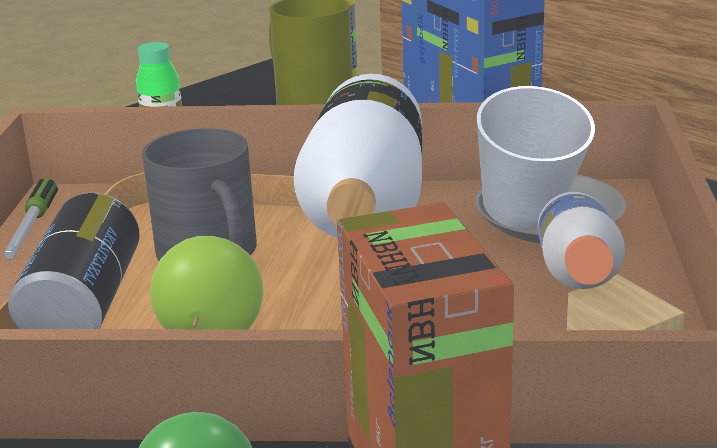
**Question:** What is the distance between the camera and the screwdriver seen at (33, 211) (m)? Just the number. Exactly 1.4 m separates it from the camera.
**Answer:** 1.4

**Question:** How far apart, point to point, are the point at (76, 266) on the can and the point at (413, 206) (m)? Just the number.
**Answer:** 0.333

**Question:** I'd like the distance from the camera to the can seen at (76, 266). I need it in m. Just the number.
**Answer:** 1.115

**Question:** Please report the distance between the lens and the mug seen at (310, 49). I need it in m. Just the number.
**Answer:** 1.638

